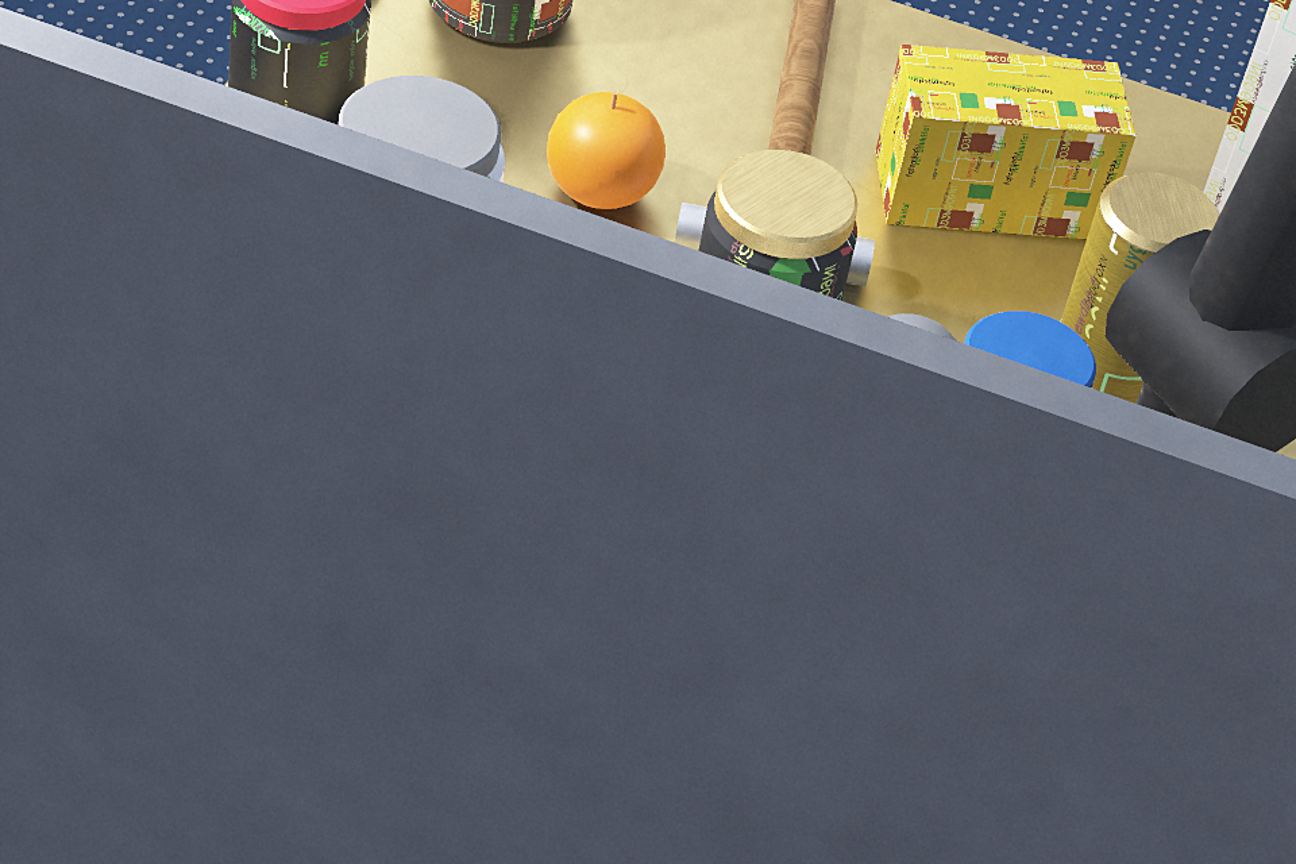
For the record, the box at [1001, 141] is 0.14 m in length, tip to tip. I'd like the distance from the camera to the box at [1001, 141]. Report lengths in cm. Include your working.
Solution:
Real size = 14.0 cm (as stated)
Edge pixels: (880, 132), (1129, 154)
Apparent size = √((1129 − 880)² + (154 − 132)²) = 250 px
Focal length ≈ 2860 px
Distance = focal length × real size / apparent size = 2860 × 14.0 / 250 = 160.2 cm
